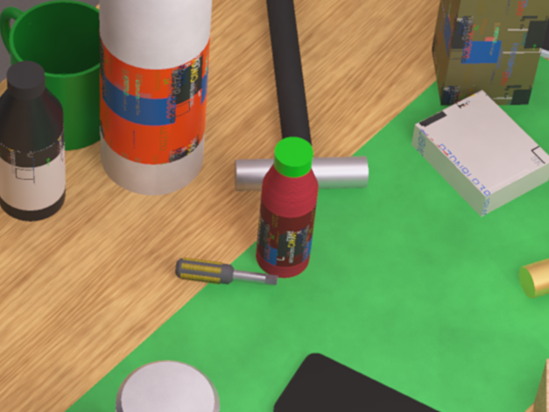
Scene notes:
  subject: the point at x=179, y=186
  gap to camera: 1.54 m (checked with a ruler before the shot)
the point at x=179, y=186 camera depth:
1.54 m
